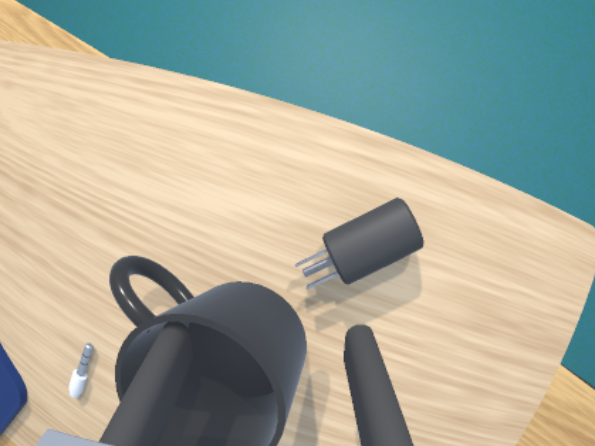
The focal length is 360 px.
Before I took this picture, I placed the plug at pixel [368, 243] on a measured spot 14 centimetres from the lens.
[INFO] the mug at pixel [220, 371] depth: 17 centimetres
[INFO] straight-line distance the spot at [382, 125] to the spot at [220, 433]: 85.4 centimetres
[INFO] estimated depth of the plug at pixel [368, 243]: 14 centimetres
